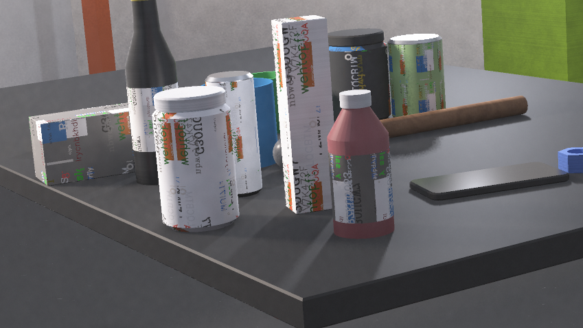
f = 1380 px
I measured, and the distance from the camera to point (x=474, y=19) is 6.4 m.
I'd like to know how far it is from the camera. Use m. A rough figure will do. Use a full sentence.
Point (x=474, y=19) is at a depth of 6.4 m.

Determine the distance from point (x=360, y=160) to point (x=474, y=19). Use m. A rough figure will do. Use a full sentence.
The straight-line distance between point (x=360, y=160) and point (x=474, y=19) is 4.9 m.

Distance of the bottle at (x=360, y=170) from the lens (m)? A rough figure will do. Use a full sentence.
In camera coordinates, the bottle at (x=360, y=170) has a depth of 1.6 m.

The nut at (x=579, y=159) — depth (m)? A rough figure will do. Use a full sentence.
Measured from the camera, the nut at (x=579, y=159) is 1.9 m away.

